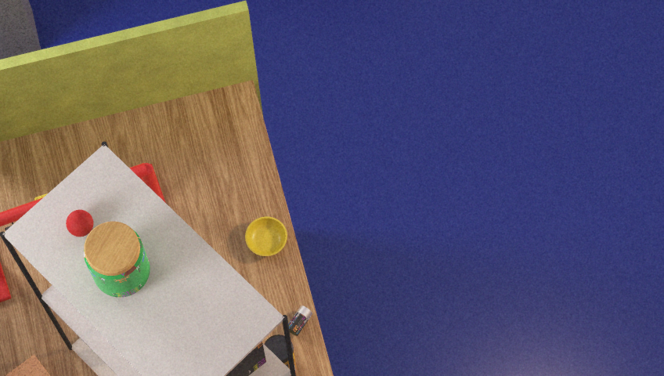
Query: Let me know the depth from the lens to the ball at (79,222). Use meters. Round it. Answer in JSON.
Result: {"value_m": 2.3}
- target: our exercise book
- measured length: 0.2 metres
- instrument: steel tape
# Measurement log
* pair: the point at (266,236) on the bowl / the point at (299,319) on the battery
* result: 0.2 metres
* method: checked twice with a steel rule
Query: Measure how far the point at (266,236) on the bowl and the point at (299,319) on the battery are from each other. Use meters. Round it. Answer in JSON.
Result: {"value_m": 0.2}
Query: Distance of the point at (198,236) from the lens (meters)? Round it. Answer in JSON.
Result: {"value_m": 2.6}
